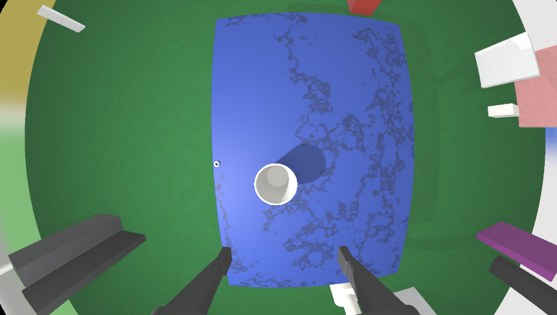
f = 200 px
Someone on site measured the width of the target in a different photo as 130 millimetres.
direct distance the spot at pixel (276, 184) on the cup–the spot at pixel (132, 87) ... 1441 millimetres
